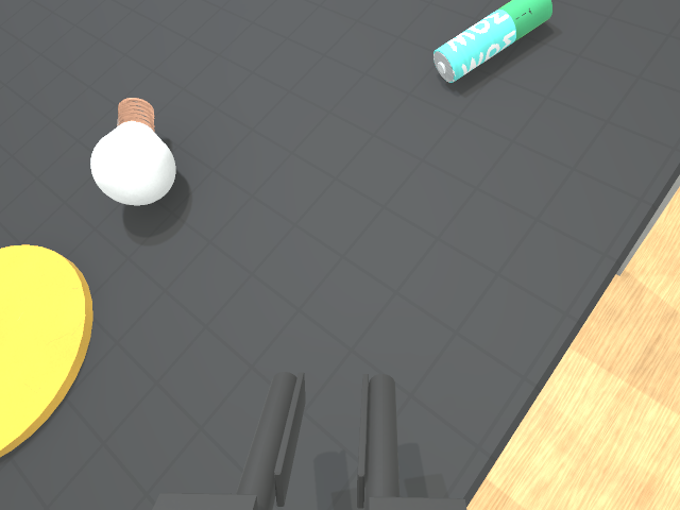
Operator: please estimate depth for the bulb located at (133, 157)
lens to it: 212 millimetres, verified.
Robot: 212 millimetres
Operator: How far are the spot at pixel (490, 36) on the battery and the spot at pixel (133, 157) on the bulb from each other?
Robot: Approximately 165 millimetres
